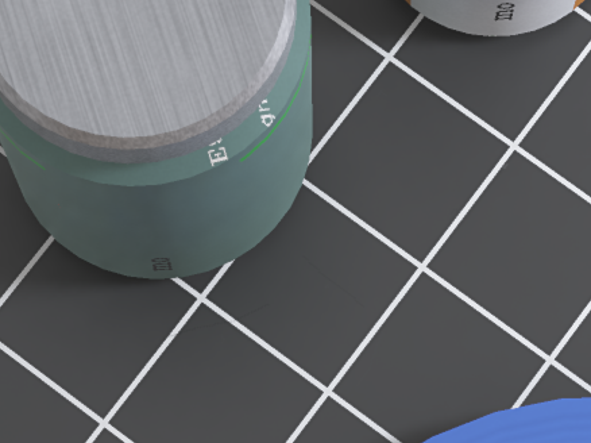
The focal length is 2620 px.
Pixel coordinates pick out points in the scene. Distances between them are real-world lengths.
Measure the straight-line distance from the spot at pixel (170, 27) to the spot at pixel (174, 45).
It comes to 0.4 centimeters.
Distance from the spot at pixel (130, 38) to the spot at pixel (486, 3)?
Approximately 12.1 centimeters.
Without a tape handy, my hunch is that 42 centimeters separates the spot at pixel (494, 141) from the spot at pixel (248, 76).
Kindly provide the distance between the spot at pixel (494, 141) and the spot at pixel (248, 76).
About 12.9 centimeters, straight-line.
